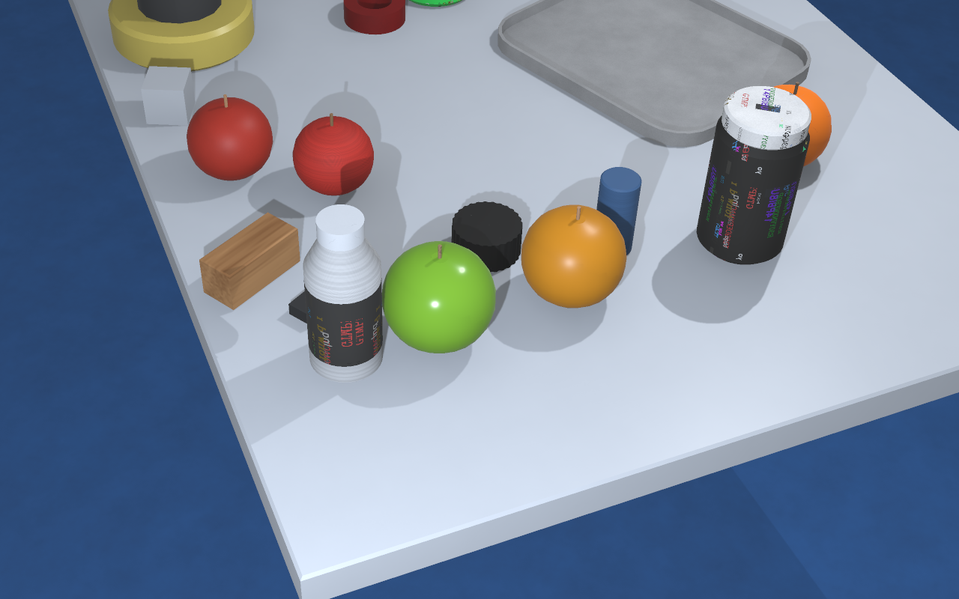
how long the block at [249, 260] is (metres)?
0.078 metres.
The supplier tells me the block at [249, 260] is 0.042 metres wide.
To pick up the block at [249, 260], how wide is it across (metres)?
0.042 metres.
